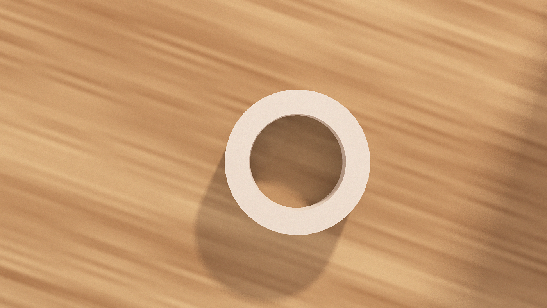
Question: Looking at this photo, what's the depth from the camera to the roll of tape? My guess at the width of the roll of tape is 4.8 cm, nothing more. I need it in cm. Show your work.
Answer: Physical size ≈ 4.8 cm
Edge pixels: (226, 178), (368, 146)
Size in pixels = √((368 - 226)² + (178 - 146)²) = 146 px
Focal length ≈ 1150 px
Distance = focal length × physical size / size in pixels = 1150 × 4.8 / 146 = 37.8 cm
